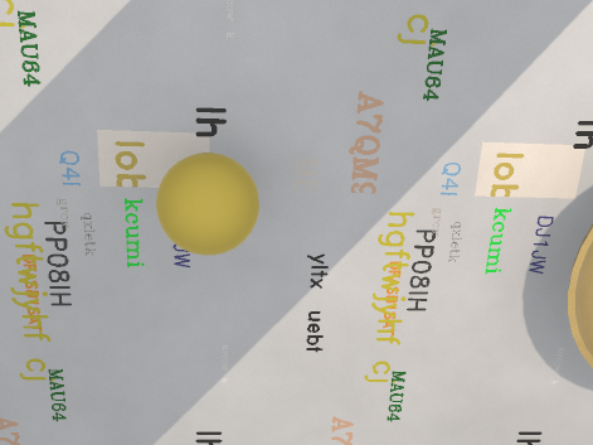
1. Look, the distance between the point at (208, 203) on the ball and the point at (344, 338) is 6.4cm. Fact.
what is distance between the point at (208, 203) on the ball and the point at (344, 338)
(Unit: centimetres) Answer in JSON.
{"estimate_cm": 6.4}
